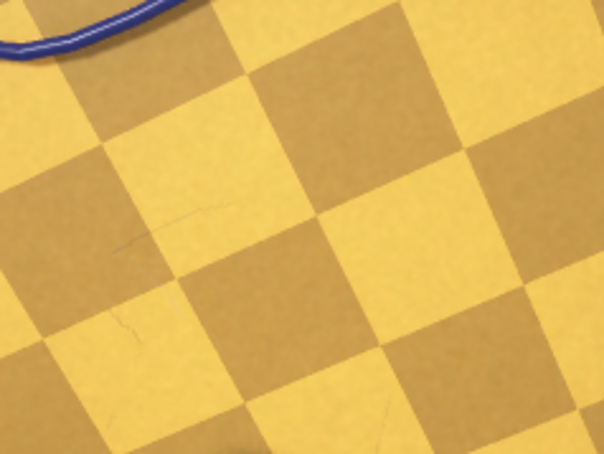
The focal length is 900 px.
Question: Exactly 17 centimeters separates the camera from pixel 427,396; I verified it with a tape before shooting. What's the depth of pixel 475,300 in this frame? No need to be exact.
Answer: 16 centimeters

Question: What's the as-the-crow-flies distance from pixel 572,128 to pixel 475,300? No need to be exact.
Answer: 3 centimeters

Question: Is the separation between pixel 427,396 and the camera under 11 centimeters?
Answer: No

